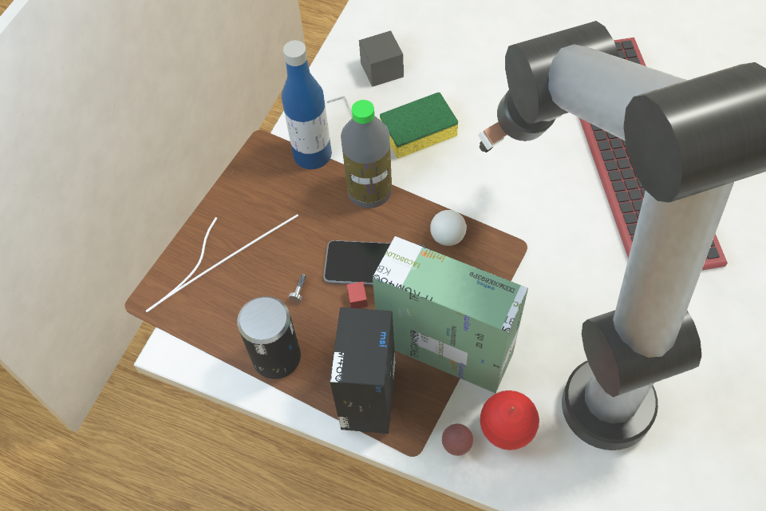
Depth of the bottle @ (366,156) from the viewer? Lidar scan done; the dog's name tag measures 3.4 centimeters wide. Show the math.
True size ≈ 6.4 cm
Edge pixels: (343, 156), (389, 152)
Apparent size = √((389 − 343)² + (156 − 152)²) = 46 px
Focal length ≈ 880 px
Depth = focal length × true size ÷ apparent size = 880 × 6.4 ÷ 46 = 122.4 cm
